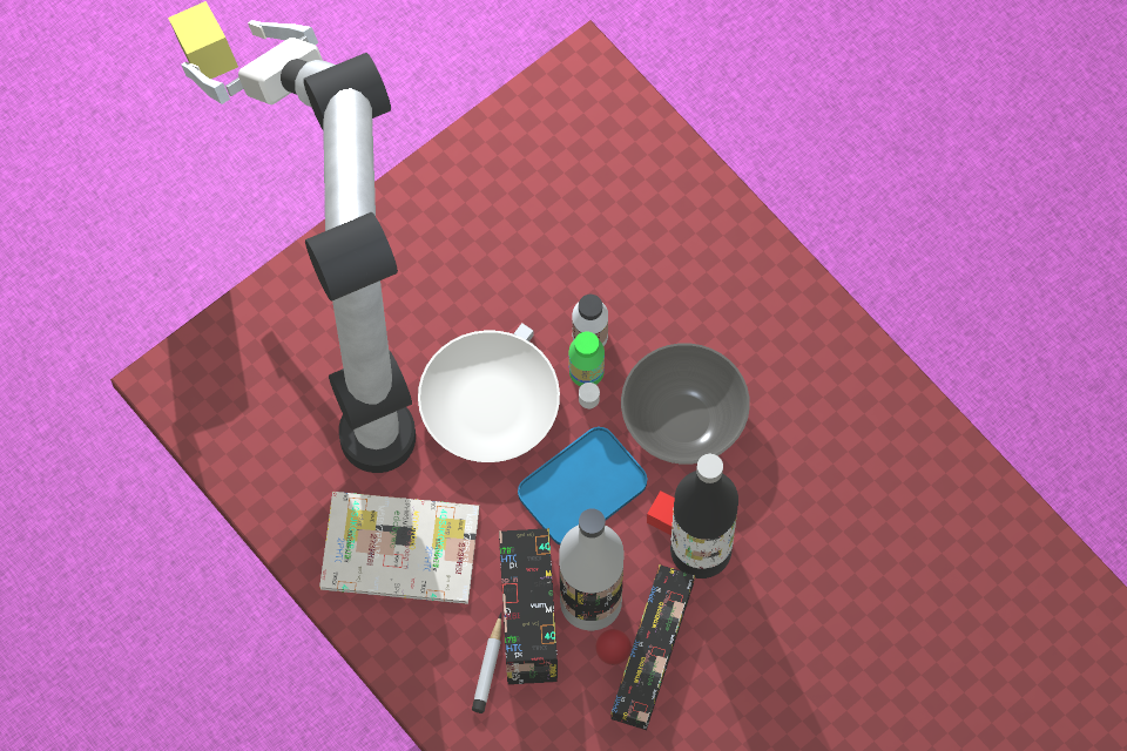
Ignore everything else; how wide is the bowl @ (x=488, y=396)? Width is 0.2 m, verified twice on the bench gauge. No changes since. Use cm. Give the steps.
Actual size ≈ 20.0 cm, as given
So the width is 20.0 cm.
